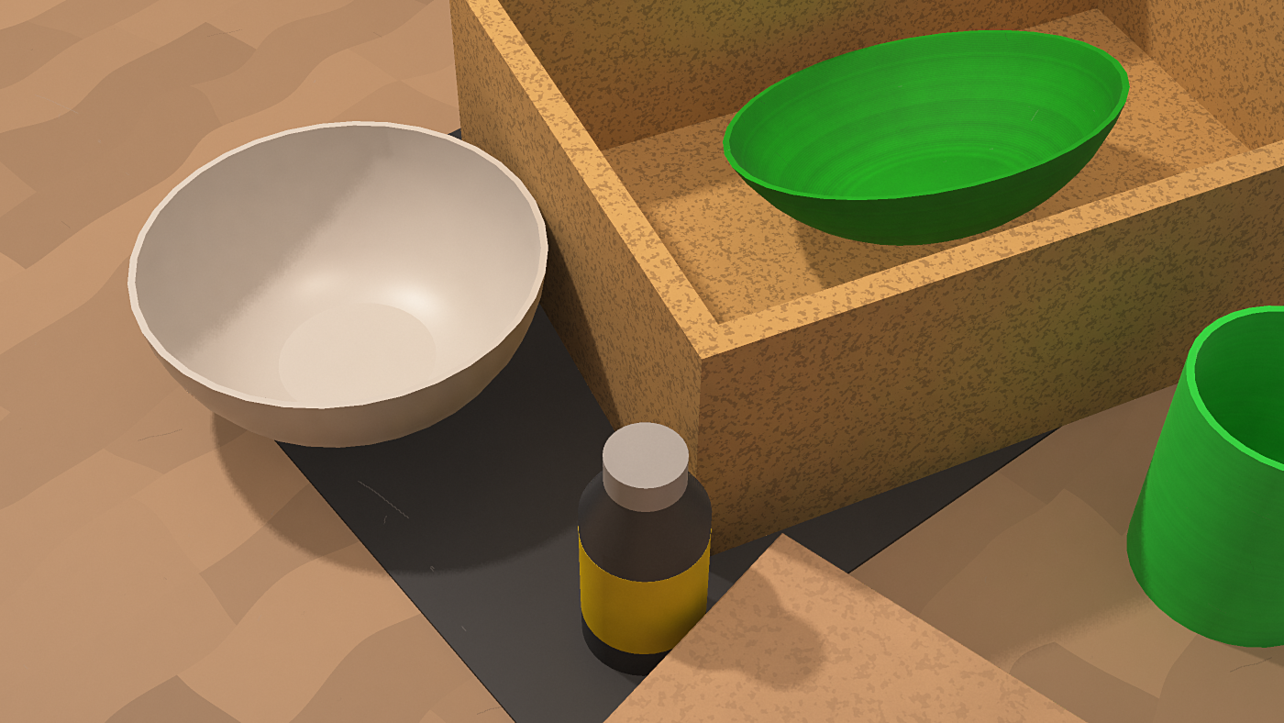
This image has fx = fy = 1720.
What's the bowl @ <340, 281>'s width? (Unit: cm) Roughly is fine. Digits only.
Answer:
17
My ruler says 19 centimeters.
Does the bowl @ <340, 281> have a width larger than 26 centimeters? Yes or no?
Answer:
no
